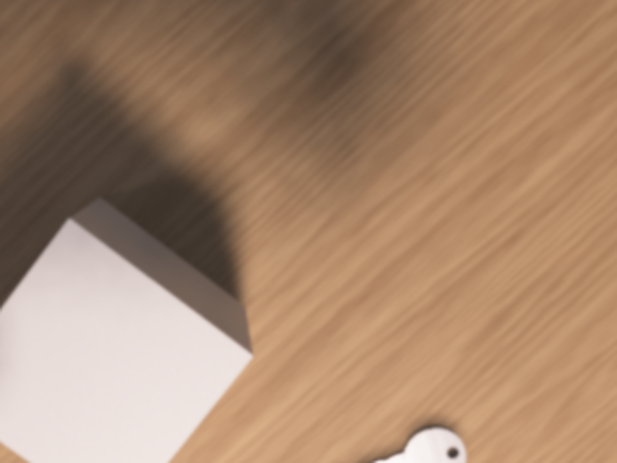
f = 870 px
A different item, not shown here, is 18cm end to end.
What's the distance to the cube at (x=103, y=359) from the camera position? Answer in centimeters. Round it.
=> 20cm
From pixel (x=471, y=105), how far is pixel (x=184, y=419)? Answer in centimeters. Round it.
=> 12cm
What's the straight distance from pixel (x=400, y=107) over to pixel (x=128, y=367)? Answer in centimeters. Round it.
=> 11cm
